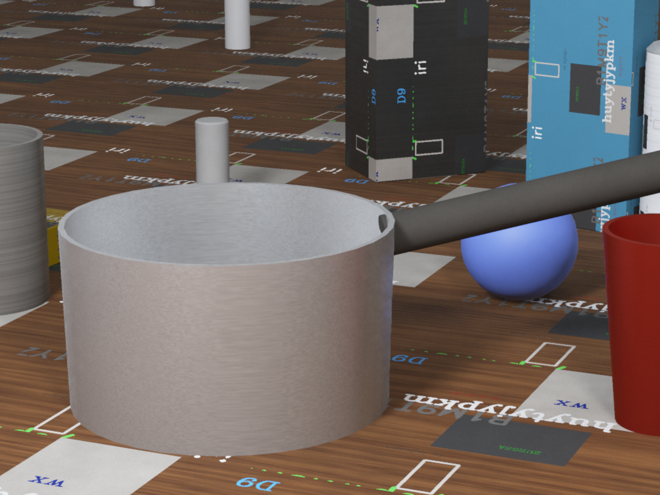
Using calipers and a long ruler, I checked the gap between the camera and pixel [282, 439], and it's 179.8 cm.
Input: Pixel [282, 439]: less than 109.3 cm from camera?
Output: no
